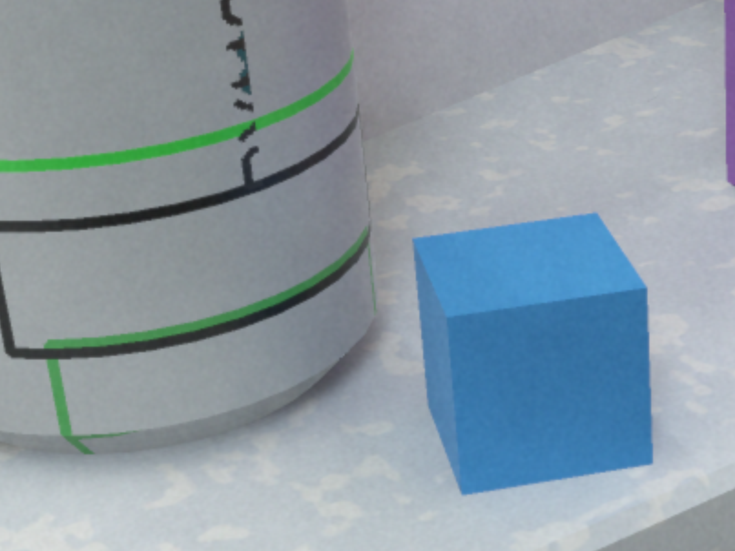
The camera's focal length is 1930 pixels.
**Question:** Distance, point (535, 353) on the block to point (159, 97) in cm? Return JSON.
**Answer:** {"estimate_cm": 5}

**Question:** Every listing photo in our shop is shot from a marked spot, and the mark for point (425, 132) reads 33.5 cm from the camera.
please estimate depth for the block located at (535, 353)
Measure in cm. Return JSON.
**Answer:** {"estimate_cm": 21.7}

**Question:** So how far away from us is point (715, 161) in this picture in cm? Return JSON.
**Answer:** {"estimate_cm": 31.1}

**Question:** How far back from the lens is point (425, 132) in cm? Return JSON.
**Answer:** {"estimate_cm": 33.5}

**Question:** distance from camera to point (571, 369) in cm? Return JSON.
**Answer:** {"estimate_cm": 21.9}

